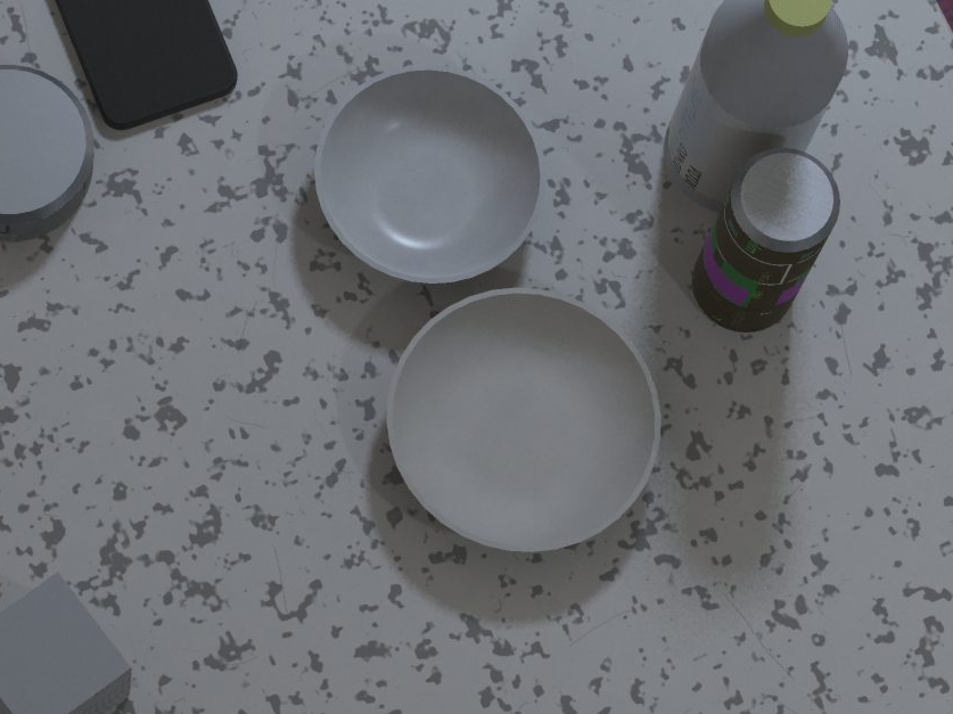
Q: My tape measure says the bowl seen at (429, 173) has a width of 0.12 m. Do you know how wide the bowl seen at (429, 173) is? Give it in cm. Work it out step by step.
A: Physical span = 12.0 cm (as stated)
Answer: 12.0 cm
